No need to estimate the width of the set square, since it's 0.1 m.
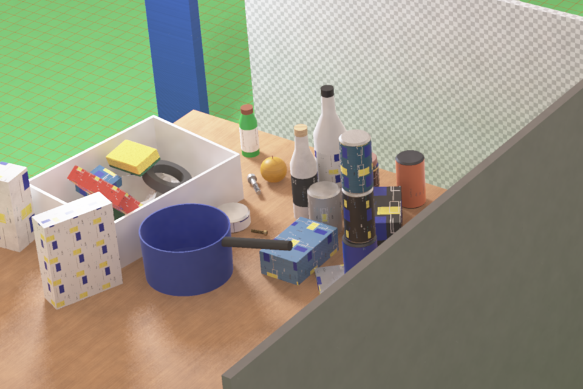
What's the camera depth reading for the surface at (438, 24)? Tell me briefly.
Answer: Maybe 4.58 m.
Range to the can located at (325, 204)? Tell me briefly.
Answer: Looks like 4.26 m.
